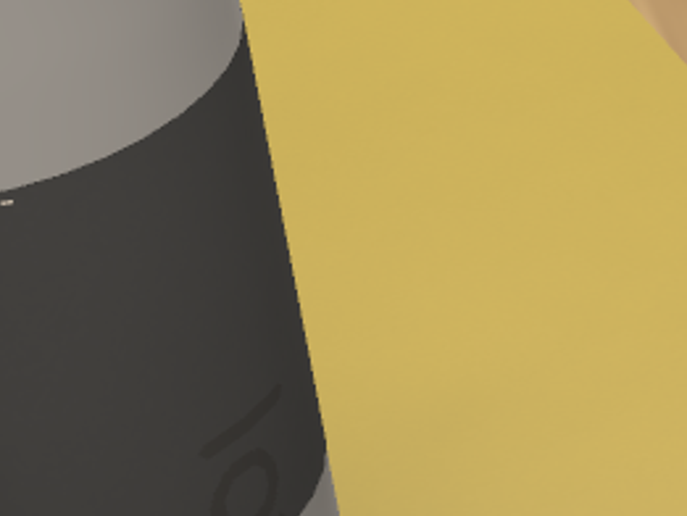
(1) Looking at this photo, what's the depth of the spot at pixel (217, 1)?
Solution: 41 centimetres from the camera.
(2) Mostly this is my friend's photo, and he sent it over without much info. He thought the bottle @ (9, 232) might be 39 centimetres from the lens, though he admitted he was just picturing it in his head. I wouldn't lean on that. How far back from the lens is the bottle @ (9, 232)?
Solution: The depth is 40 centimetres.
